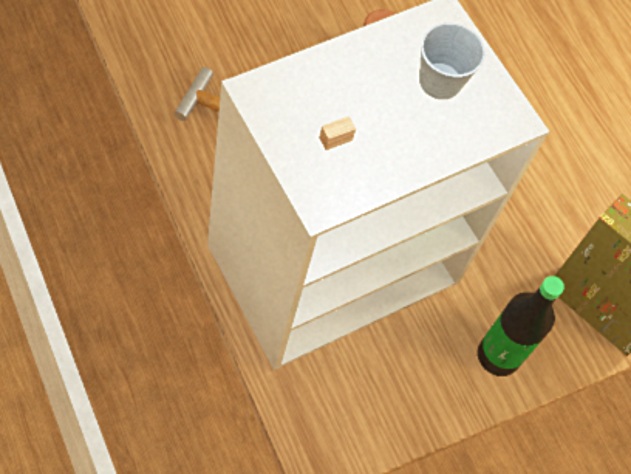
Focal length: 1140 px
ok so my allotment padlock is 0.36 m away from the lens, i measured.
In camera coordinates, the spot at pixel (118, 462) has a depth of 2.5 m.
